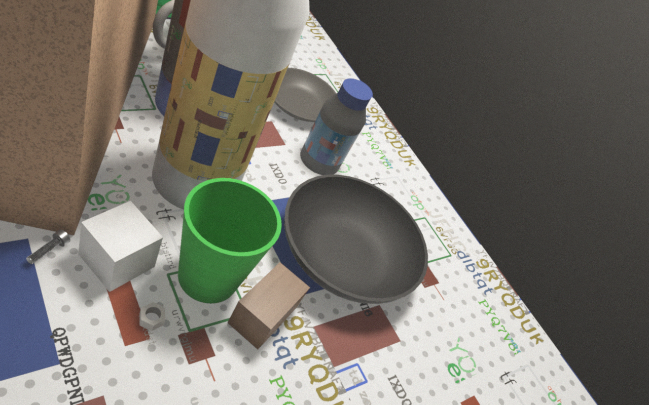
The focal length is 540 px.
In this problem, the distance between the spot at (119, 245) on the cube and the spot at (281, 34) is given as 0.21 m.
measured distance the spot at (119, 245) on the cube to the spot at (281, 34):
0.21 m.
